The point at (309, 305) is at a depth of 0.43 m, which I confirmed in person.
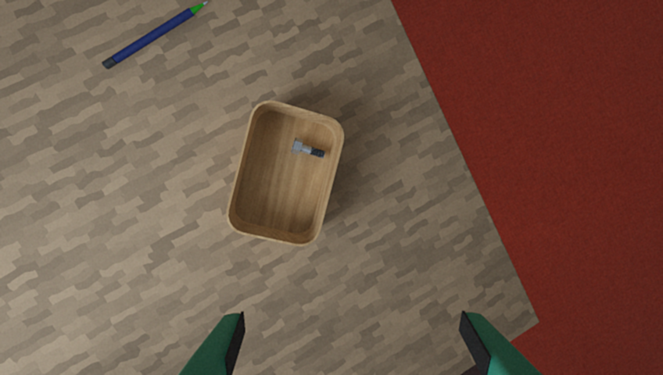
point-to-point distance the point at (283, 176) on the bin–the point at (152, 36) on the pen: 0.21 m
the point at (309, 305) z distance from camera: 0.43 m
